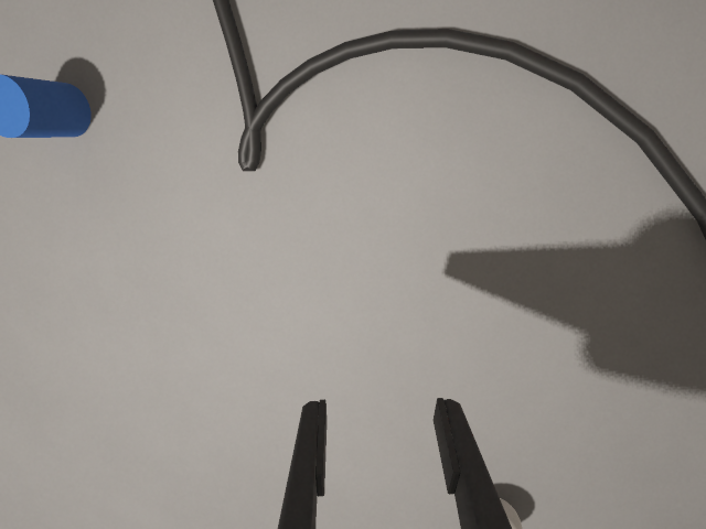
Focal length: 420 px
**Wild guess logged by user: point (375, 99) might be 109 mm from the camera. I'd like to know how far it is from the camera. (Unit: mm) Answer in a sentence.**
In camera coordinates, point (375, 99) has a depth of 171 mm.

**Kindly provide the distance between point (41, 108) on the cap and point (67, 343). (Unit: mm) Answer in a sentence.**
The segment joining point (41, 108) on the cap and point (67, 343) has a length of 132 mm.

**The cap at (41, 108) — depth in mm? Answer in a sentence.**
In camera coordinates, the cap at (41, 108) has a depth of 171 mm.

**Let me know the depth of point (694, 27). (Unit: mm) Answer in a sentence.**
The camera is separated from point (694, 27) by 144 mm.

